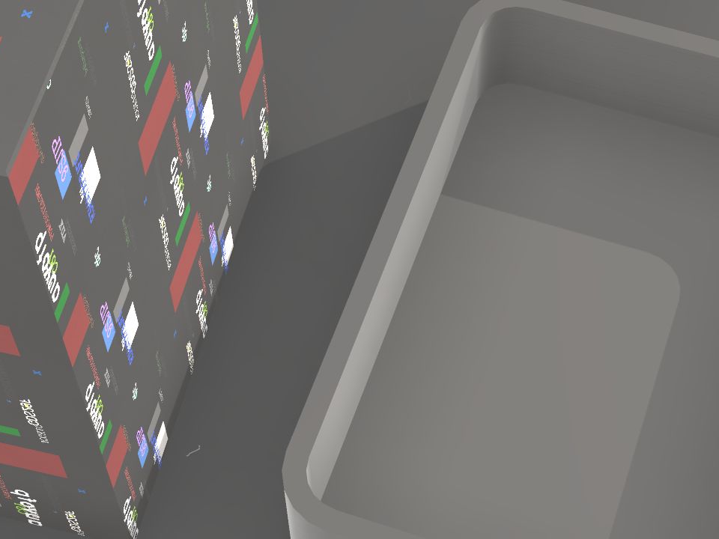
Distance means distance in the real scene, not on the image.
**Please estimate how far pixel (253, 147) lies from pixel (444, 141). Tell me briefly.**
2.6 inches or so.

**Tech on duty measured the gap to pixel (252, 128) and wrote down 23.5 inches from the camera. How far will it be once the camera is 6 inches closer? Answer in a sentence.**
That comes to 17.5 inches.

